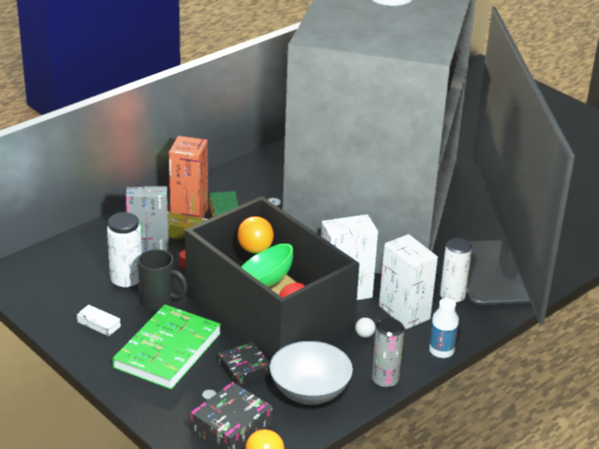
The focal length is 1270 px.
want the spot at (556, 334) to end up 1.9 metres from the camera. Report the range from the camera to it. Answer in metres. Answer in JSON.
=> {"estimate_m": 3.9}
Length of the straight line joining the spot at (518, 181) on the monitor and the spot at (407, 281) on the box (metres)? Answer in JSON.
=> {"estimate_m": 0.3}
